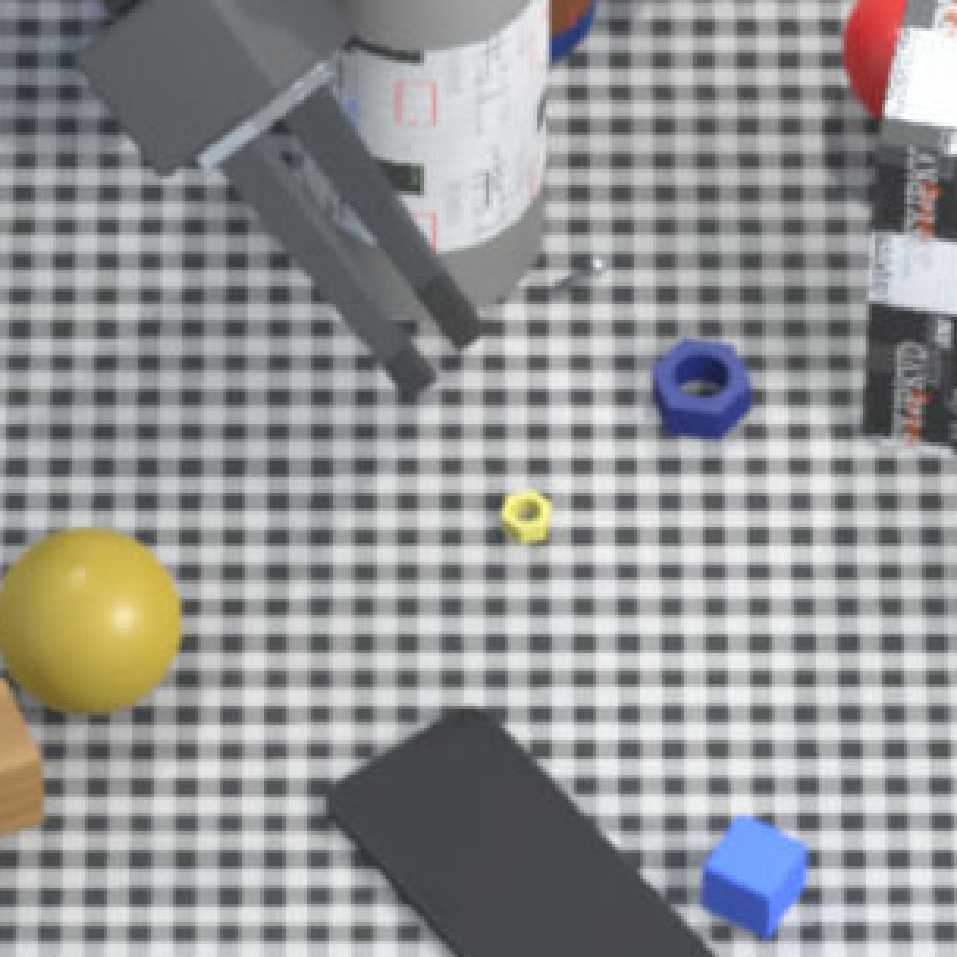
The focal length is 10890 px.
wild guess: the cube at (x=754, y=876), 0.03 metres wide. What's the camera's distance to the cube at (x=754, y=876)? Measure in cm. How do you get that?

Physical size ≈ 3.3 cm
Edges: (712, 855), (796, 897)
Size in pixels = √((796 − 712)² + (897 − 855)²) = 94 px
Distance from the camera = focal length × physical size ÷ size in pixels = 10890 × 3.3 ÷ 94 = 382.3 cm
